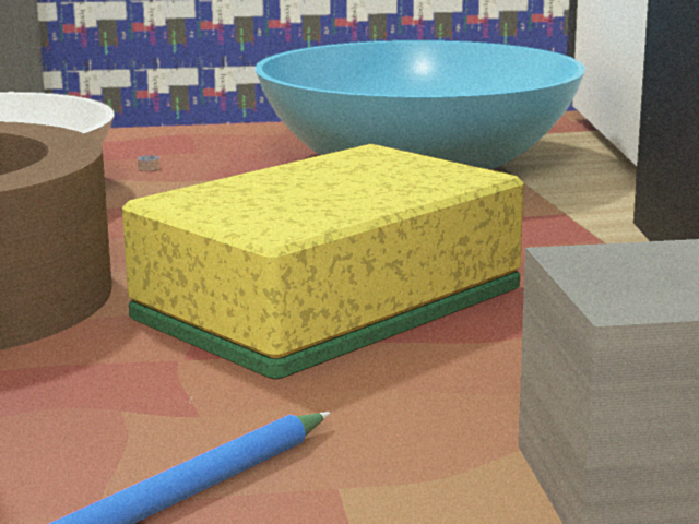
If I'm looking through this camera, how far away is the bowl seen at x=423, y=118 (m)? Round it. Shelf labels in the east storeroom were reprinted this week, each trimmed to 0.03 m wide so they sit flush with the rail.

0.51 m

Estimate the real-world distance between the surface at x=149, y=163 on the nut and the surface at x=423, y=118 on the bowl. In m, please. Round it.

0.14 m

